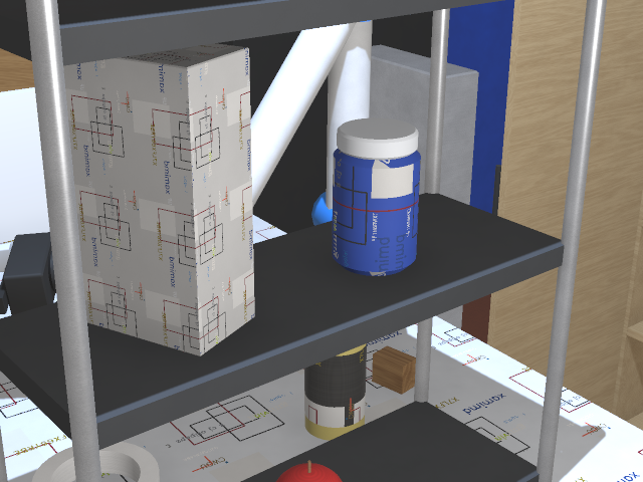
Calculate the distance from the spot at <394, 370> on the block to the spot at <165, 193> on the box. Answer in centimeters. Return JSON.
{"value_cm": 49.7}
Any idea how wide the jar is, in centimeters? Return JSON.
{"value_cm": 6.2}
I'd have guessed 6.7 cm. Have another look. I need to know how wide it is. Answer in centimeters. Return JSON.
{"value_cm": 6.2}
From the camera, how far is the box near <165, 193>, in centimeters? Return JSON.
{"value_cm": 59.9}
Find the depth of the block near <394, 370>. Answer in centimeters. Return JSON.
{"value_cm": 103.8}
